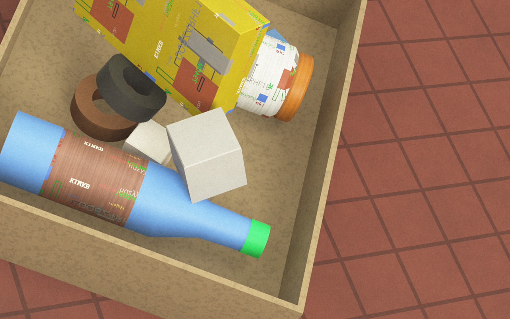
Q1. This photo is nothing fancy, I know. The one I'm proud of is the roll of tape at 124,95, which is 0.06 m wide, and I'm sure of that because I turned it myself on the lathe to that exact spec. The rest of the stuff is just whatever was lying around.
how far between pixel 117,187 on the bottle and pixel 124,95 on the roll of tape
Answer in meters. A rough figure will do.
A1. 0.09 m.

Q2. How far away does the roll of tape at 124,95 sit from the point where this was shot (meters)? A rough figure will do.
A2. 1.14 m.

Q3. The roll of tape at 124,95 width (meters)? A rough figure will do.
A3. 0.06 m.

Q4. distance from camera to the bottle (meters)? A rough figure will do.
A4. 1.1 m.

